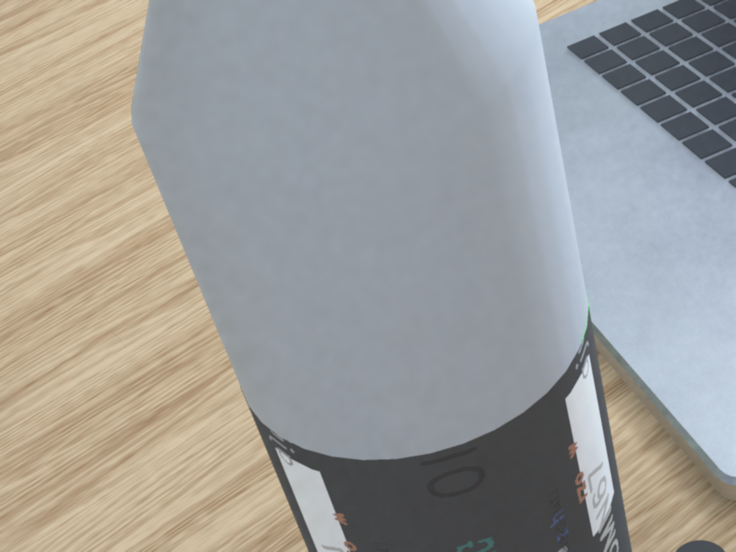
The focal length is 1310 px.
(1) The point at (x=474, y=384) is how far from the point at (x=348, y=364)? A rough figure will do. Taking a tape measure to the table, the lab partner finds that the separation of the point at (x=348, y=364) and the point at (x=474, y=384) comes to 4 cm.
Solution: 4 cm.
